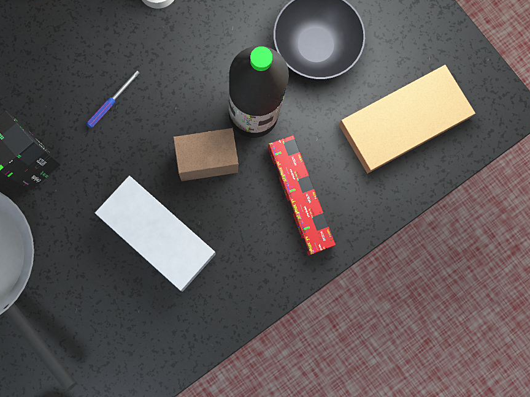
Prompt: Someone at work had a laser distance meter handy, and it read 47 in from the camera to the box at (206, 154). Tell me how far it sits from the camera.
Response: 47 in from the camera.

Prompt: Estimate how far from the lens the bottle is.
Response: The depth is 41 in.

